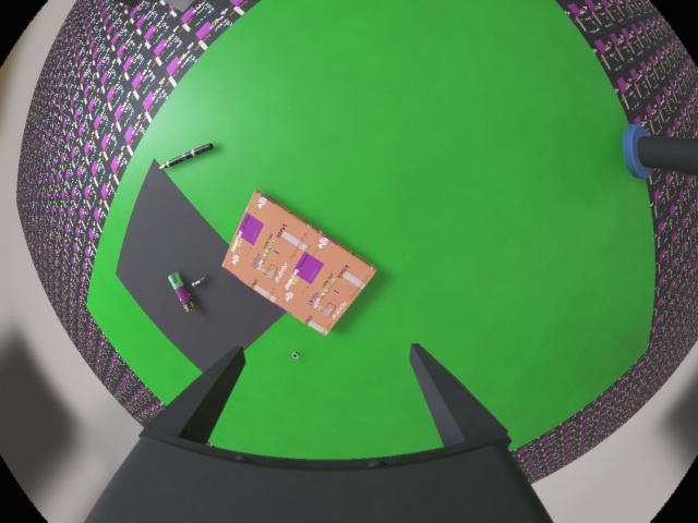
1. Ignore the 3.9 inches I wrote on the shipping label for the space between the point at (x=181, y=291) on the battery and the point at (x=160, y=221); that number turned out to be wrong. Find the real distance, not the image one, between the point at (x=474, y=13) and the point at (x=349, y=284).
About 15.4 inches
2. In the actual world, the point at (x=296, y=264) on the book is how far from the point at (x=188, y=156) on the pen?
About 8.3 inches
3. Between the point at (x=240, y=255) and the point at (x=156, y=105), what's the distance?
About 50 inches
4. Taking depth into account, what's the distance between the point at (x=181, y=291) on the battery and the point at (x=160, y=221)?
About 4.6 inches
